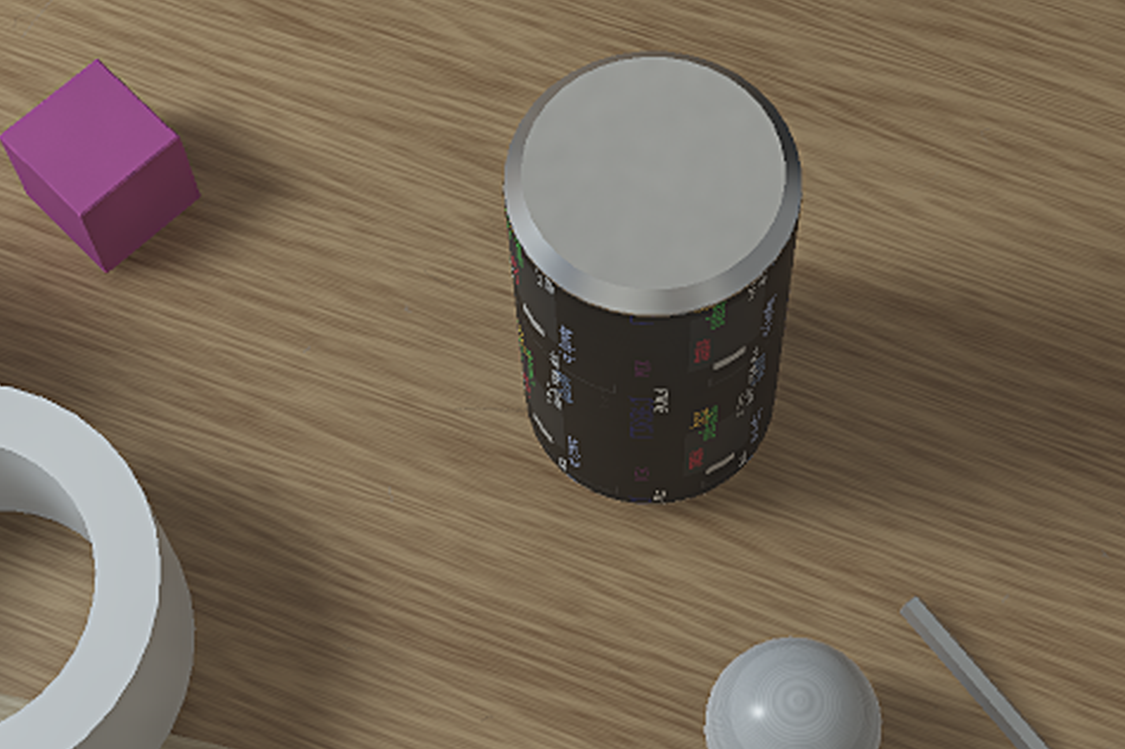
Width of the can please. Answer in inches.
2.5 inches
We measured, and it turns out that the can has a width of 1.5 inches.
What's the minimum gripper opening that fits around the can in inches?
1.5 inches
